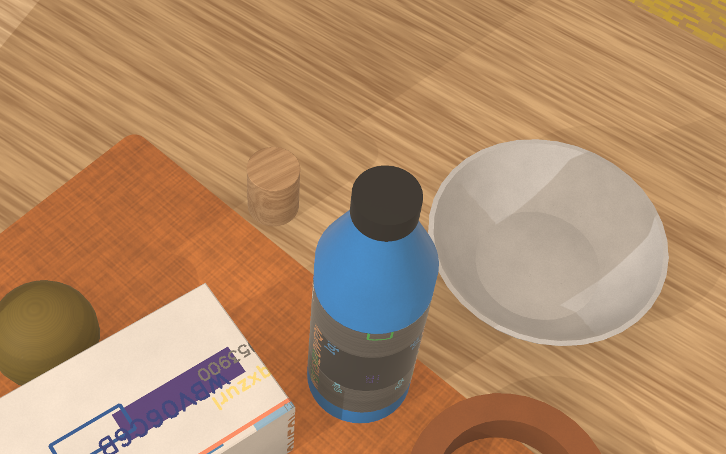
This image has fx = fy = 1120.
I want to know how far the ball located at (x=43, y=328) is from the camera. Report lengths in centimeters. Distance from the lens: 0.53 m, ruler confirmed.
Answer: The depth is 53 centimeters.
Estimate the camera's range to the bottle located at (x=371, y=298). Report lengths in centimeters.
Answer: The camera is 46.7 centimeters from the bottle located at (x=371, y=298).
